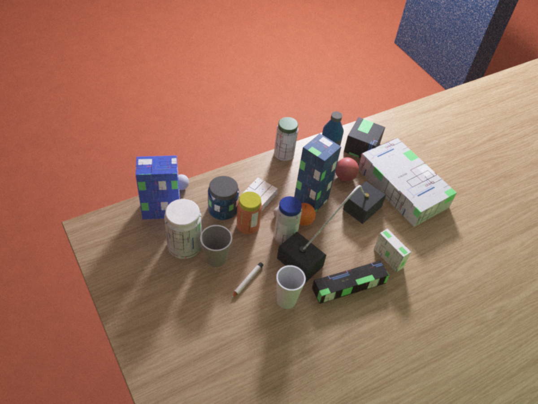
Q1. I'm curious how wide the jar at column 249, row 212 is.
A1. 0.2 ft

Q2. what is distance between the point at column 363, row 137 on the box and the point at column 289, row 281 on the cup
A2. 1.8 ft

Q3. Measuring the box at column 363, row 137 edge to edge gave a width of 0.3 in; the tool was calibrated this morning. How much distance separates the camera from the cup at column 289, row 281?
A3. 4.3 ft

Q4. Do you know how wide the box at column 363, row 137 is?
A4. It looks closer to 0.3 ft, so I'd double-check that 0.3 in.

